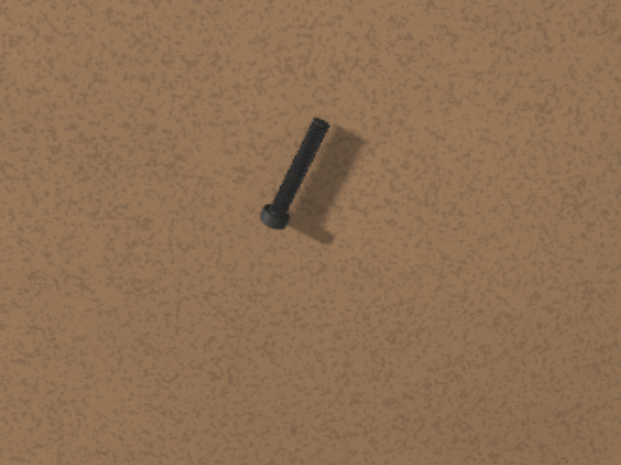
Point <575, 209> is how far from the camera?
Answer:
About 0.162 m
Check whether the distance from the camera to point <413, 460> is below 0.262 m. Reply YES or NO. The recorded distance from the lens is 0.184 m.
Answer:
YES
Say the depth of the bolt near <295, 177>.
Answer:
About 0.159 m
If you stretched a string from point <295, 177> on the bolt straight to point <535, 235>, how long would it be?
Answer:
About 0.041 m
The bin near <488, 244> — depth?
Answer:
About 0.166 m
